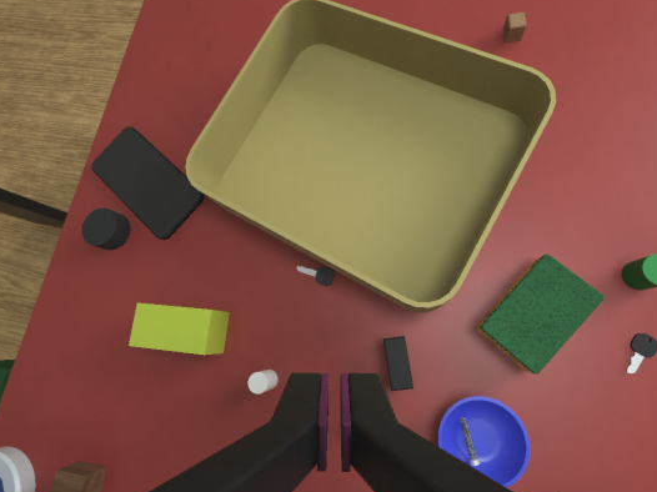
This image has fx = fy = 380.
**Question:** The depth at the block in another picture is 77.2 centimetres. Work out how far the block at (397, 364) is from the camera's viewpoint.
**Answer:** The camera is 34.7 centimetres from the block at (397, 364).

